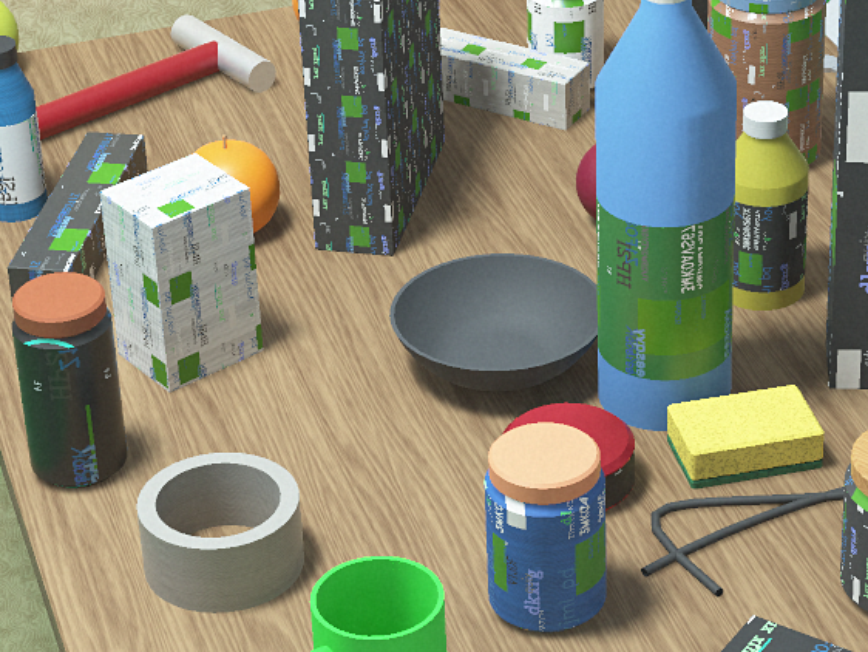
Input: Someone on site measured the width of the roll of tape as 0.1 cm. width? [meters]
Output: About 0.1m, going by the photo. Is 0.1 cm a typo?
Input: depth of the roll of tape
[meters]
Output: 1.69m
